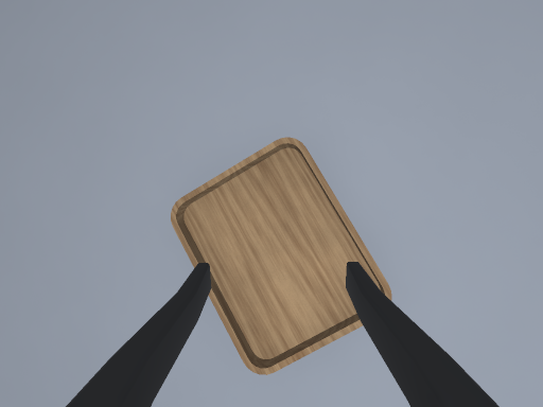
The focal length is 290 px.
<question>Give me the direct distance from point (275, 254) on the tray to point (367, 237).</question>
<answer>roughly 0.064m</answer>
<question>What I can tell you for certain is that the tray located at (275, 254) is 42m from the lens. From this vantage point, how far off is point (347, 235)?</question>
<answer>roughly 0.2m</answer>
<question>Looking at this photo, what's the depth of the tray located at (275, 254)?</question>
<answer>I think there's been a mix-up: it looks like 0.206m, not 42m.</answer>
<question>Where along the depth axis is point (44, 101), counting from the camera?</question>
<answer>roughly 0.241m</answer>
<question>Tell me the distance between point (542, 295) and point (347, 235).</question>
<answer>roughly 0.125m</answer>
